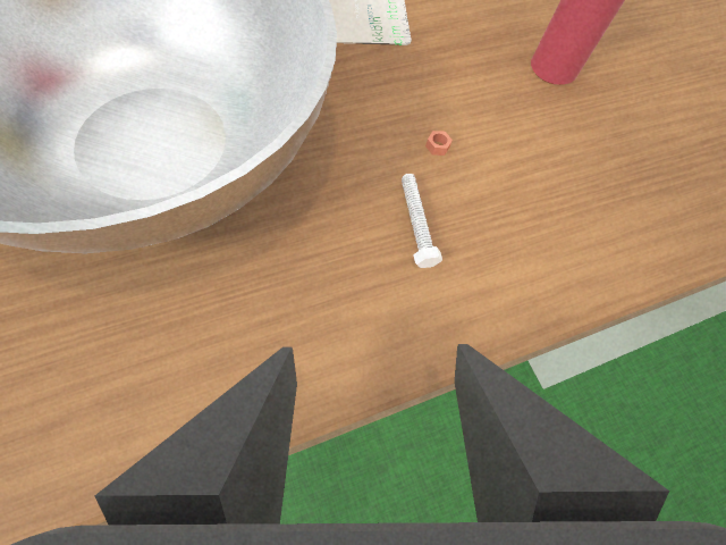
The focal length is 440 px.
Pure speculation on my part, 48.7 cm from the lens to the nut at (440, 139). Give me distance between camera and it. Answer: approx. 19.9 cm
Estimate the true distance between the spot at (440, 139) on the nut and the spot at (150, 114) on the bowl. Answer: approx. 12.7 cm
